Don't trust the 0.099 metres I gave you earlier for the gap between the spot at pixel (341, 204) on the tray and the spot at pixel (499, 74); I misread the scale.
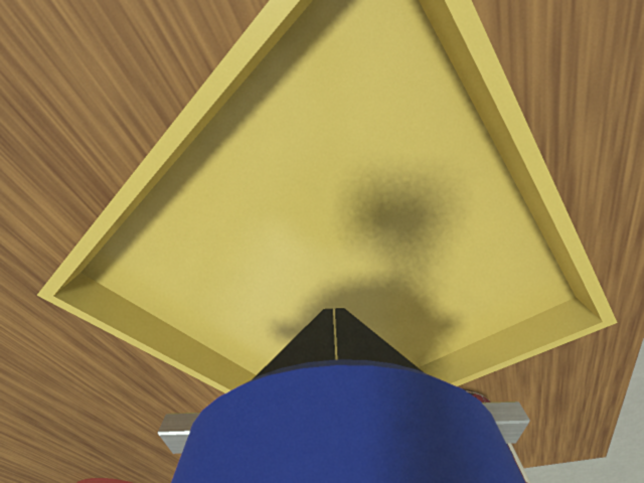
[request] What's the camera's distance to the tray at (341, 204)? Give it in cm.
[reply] ~12.7 centimeters
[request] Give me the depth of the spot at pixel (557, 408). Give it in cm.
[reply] ~22.7 centimeters
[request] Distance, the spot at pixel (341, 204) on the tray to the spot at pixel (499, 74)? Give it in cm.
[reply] ~7.1 centimeters
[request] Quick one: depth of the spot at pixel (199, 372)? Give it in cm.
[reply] ~16.8 centimeters
